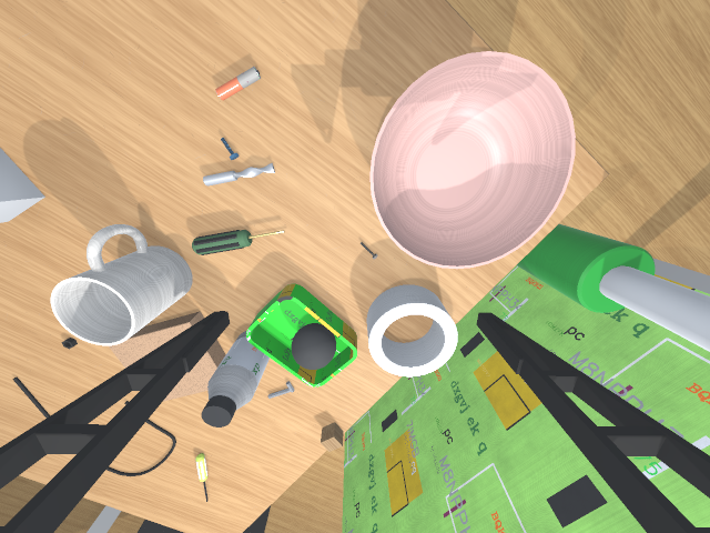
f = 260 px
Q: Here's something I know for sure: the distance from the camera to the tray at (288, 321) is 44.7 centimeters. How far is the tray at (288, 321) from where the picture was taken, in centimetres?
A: It's 44.7 cm away.
